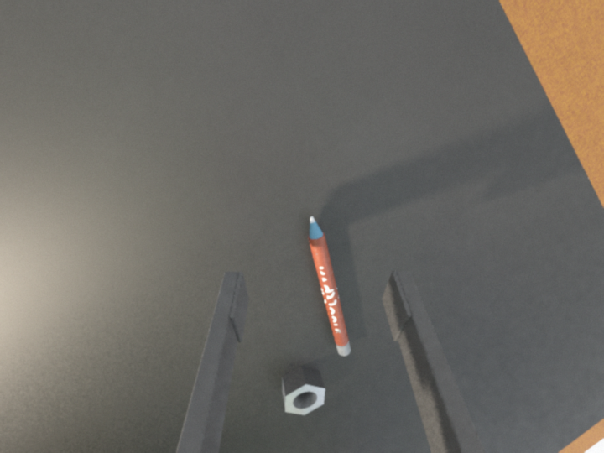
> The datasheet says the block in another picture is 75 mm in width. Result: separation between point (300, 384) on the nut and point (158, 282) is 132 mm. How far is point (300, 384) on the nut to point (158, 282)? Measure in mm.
132mm
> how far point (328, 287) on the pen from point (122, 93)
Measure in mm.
It comes to 155mm.
